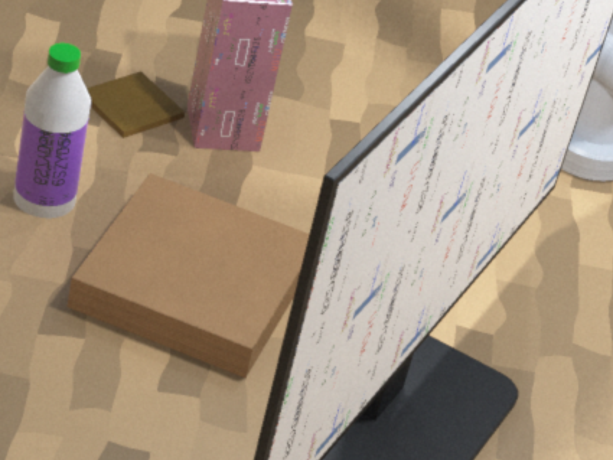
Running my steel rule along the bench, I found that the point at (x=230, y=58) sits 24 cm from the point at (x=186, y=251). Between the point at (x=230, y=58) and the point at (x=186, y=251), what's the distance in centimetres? 24
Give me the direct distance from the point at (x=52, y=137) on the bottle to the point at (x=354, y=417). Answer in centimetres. 45
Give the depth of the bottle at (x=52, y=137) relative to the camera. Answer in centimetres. 199
